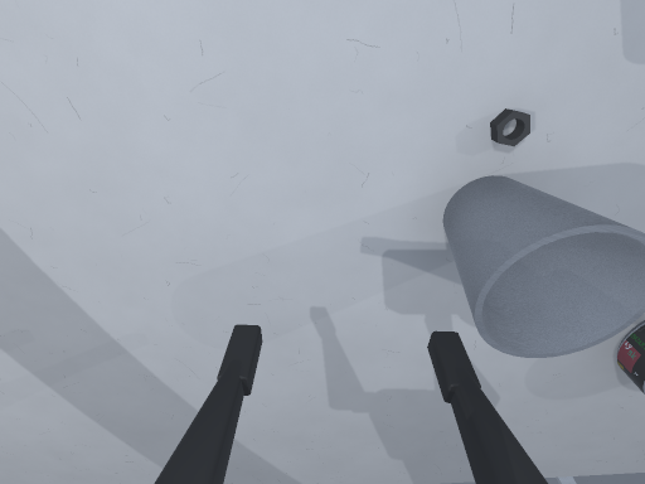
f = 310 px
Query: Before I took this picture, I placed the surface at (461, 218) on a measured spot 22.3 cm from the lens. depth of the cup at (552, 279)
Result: Roughly 22.4 cm.
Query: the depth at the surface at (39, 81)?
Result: Roughly 21.6 cm.
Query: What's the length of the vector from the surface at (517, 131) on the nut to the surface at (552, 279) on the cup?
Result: Roughly 10.8 cm.
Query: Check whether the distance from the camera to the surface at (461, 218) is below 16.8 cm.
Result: No.
